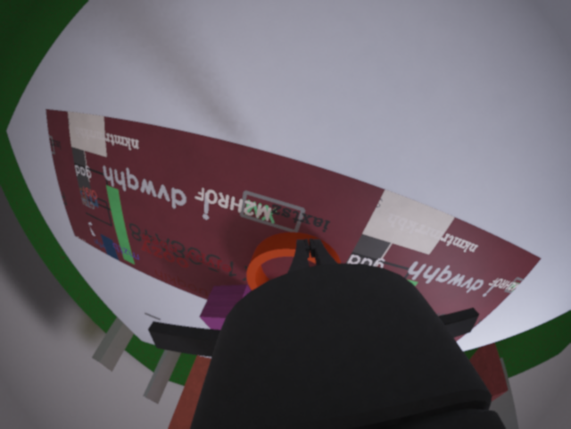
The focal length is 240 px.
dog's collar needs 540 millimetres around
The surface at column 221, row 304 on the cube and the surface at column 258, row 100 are 216 millimetres apart.
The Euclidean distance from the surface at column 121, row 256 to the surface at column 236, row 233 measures 220 millimetres.
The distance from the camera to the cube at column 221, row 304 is 255 millimetres.
